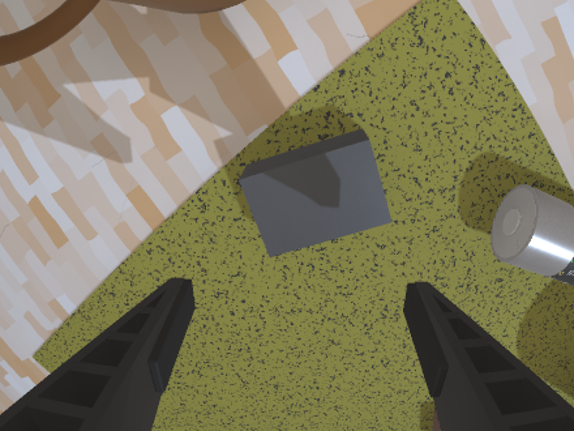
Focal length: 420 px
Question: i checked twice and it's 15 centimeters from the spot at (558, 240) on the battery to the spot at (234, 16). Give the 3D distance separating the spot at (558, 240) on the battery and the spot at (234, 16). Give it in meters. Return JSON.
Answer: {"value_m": 0.15}

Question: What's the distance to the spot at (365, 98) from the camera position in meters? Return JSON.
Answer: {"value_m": 0.155}

